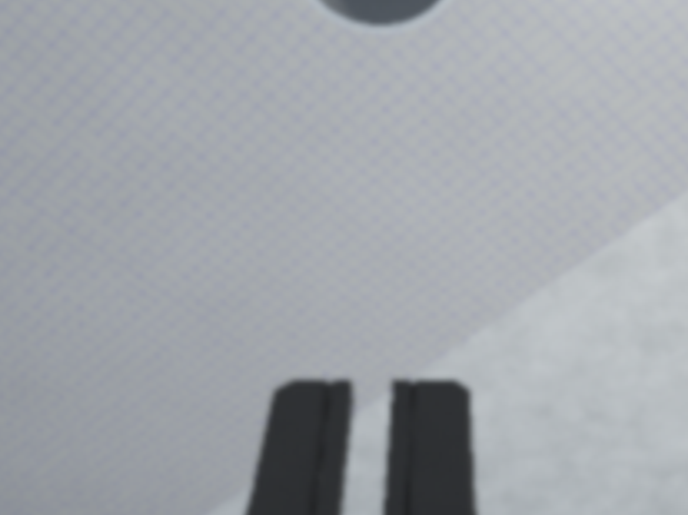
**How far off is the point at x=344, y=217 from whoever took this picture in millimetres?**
591

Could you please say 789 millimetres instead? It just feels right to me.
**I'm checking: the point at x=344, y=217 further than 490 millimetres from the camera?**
Yep.

